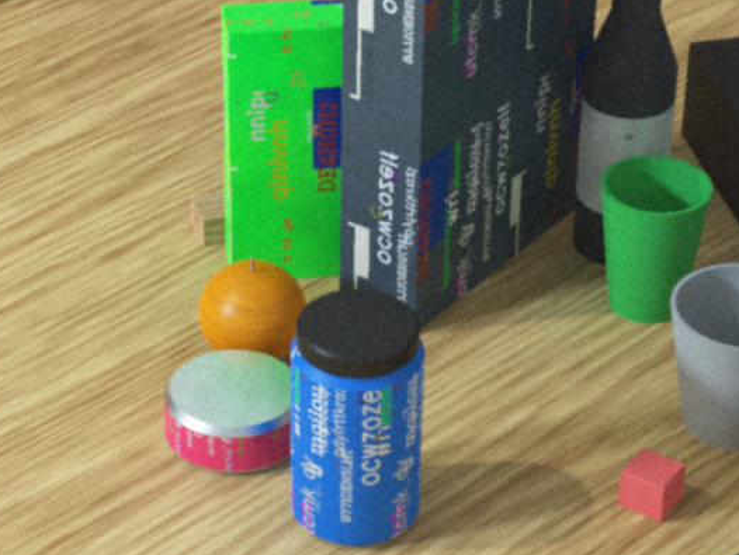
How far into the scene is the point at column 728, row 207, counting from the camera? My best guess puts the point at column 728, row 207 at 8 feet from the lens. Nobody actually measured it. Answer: 6 feet
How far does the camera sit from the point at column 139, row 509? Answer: 5 feet
